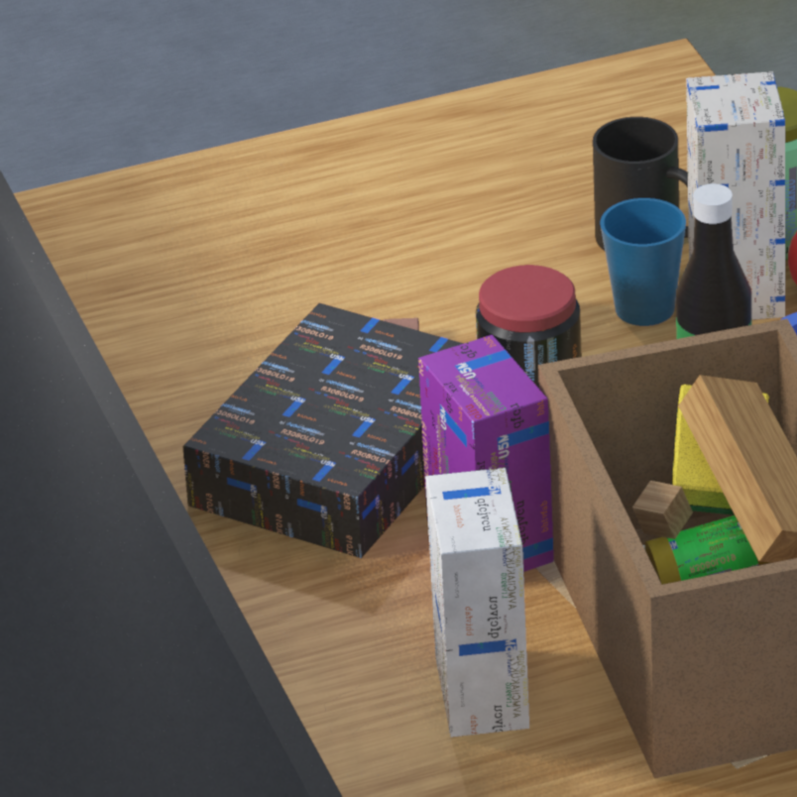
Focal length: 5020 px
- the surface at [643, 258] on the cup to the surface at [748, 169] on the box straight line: 0.4 ft.
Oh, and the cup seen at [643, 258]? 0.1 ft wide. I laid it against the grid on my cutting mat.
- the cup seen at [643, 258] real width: 0.1 ft.
